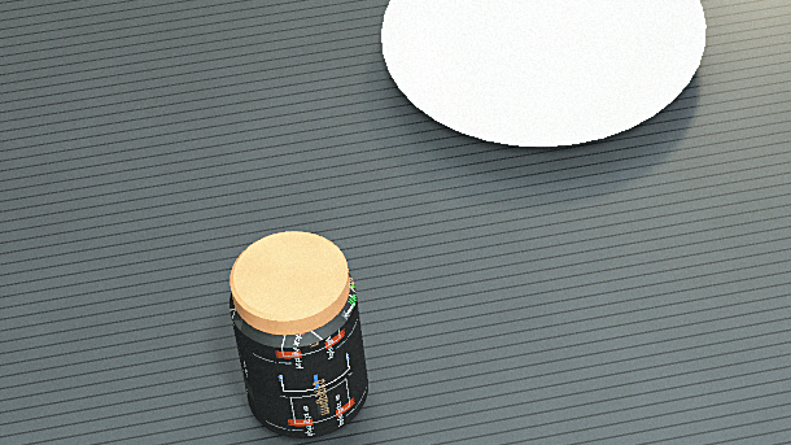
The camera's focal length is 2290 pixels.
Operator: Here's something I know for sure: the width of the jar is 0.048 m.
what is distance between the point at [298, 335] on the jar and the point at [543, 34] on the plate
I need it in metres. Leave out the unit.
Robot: 0.256
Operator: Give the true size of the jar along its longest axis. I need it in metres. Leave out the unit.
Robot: 0.085
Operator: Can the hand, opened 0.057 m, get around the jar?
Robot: Yes.
